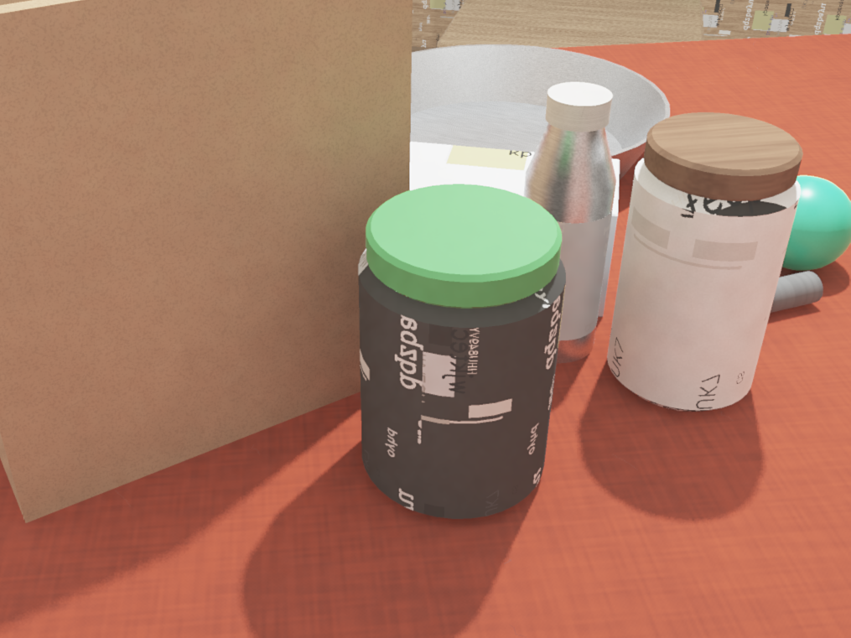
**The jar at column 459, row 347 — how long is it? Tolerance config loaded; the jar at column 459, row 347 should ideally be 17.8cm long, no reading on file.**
14.2cm

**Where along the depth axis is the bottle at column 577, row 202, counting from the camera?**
45.3cm

